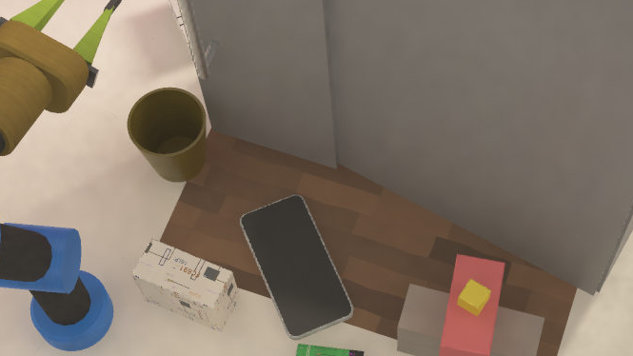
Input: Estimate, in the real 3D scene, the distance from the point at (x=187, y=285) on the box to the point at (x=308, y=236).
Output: ~5.8 in
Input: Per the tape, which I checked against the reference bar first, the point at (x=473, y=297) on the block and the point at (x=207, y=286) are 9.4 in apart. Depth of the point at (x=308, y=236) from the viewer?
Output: ~45.6 in
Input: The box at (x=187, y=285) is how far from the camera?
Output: ~42.6 in
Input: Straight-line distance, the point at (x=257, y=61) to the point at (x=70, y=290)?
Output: ~9.7 in
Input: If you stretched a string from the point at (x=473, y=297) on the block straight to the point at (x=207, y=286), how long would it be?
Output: 9.4 in
